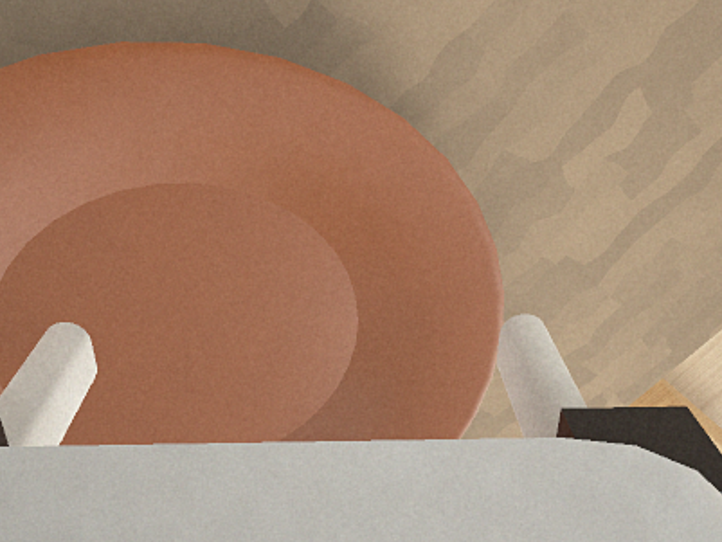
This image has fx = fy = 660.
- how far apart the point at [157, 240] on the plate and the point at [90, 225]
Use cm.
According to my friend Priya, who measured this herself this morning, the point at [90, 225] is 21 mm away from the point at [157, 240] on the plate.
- I get 2.1 cm.
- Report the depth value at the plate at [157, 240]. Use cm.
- 21.5 cm from the camera.
